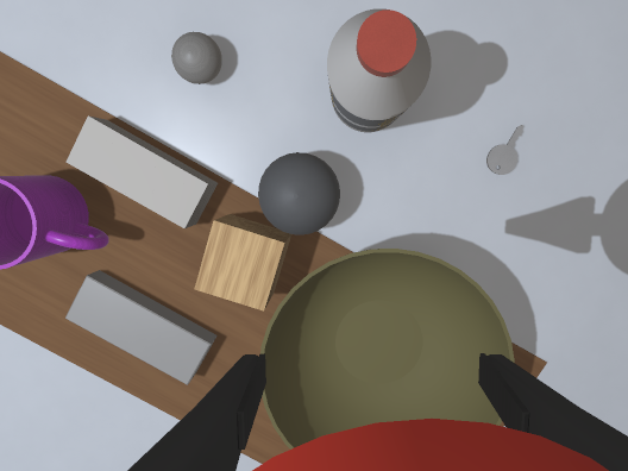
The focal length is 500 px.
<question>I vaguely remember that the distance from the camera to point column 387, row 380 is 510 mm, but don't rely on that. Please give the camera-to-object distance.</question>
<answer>455 mm</answer>
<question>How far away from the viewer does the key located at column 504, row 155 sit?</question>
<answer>425 mm</answer>
